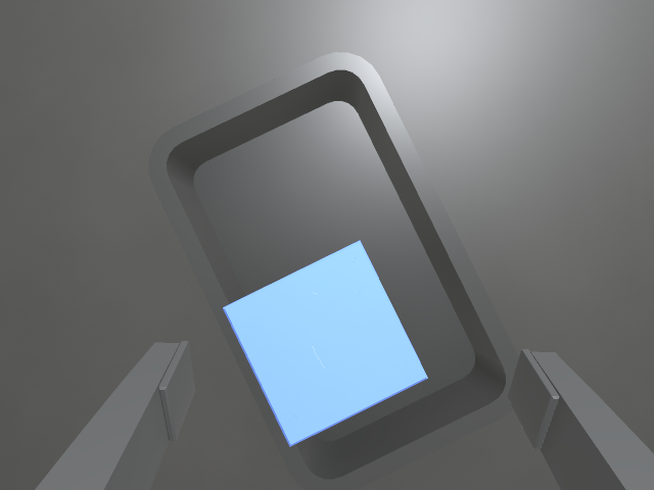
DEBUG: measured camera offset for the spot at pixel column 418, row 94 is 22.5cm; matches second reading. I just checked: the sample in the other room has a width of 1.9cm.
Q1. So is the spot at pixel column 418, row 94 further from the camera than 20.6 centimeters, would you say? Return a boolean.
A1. True

